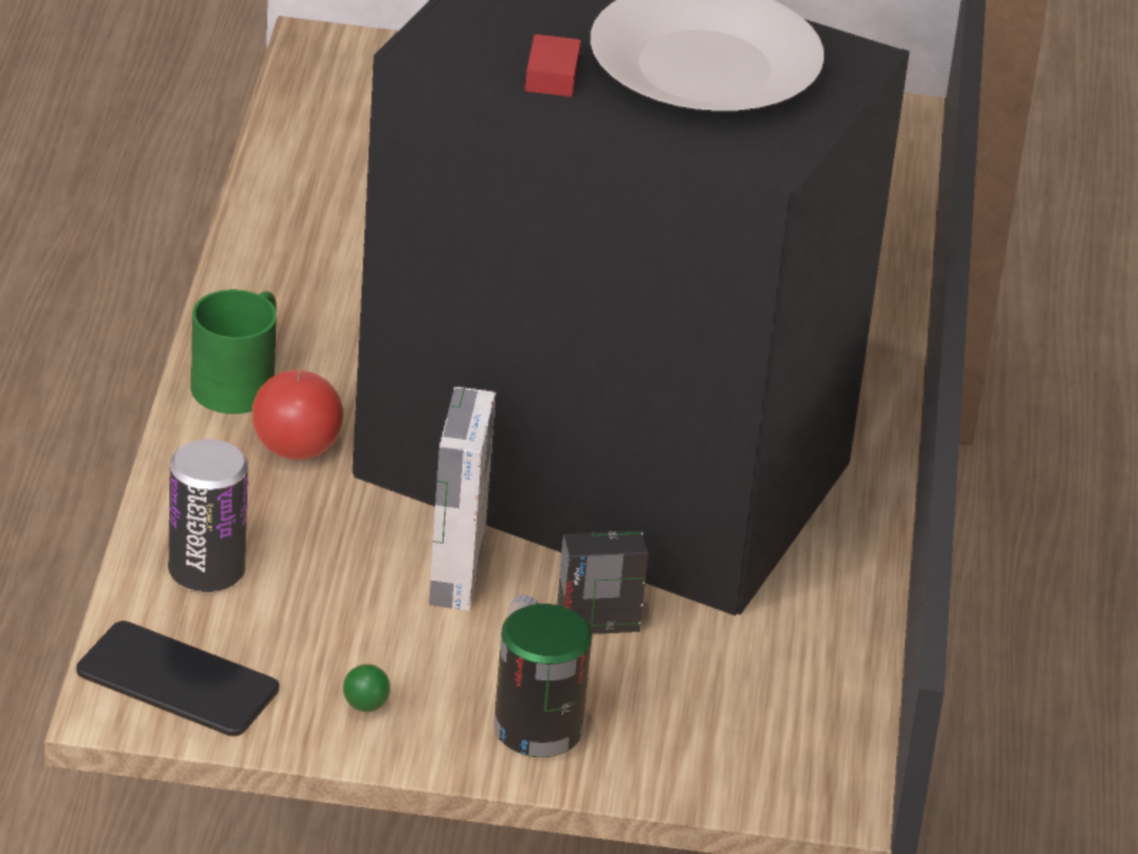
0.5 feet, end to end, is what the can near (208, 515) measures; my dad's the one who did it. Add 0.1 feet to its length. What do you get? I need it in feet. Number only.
0.6
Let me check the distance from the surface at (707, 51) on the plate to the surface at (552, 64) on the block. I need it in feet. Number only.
0.5
